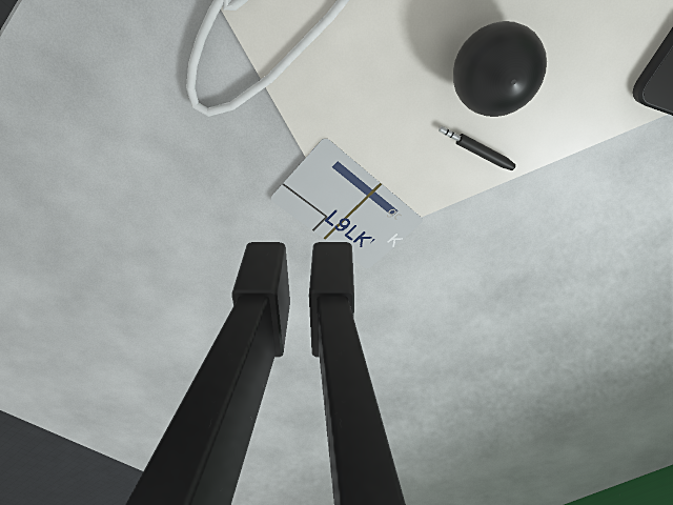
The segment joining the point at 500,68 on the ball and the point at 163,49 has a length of 17 cm.
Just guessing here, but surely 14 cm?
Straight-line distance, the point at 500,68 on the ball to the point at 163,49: 17 cm.
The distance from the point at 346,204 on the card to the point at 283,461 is 31 cm.
